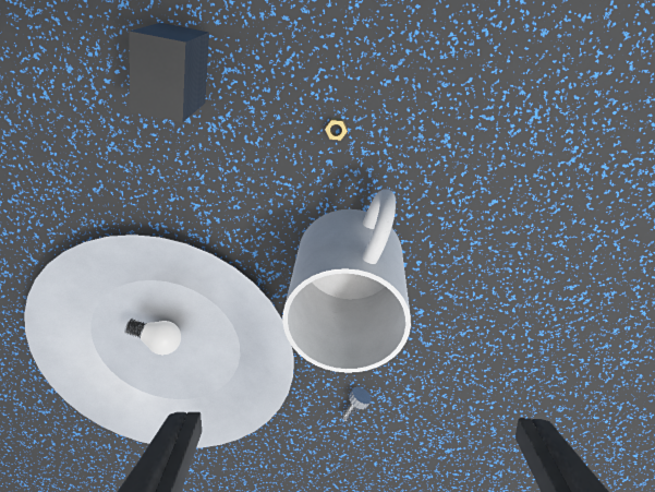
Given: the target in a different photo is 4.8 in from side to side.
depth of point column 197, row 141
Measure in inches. About 14.2 in.
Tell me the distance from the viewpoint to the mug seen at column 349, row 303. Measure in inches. About 16 in.
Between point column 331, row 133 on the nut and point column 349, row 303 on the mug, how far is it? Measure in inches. About 5.3 in.
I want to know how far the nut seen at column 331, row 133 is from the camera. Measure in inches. About 13.7 in.
